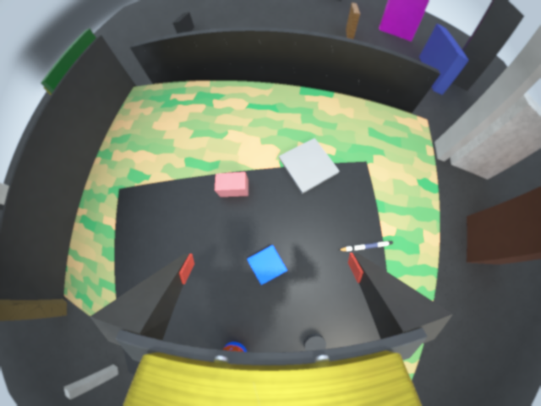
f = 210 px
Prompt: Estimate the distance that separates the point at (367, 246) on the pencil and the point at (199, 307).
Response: About 0.327 metres

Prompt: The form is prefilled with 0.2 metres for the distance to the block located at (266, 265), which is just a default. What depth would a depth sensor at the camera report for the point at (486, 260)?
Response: About 0.743 metres

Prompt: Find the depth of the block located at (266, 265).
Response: About 0.314 metres

